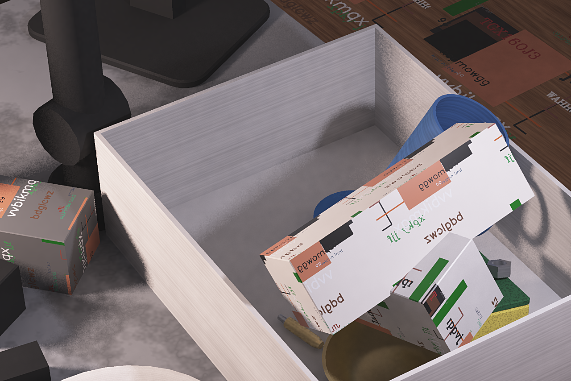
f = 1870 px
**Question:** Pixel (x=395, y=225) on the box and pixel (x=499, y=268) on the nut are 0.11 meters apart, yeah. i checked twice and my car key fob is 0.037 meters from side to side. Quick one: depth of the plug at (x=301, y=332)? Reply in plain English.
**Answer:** Depth: 1.26 meters.

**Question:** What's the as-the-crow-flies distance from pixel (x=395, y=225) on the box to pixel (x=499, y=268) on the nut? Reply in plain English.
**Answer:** I get 0.11 meters.

